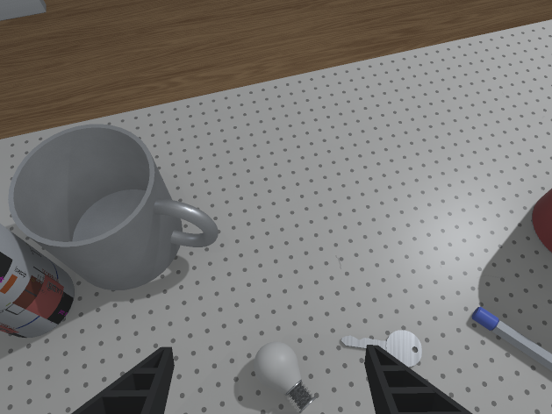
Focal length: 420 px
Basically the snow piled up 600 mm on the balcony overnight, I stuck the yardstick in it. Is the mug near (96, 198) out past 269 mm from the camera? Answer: Yes.
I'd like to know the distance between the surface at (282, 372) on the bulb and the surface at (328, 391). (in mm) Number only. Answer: 42
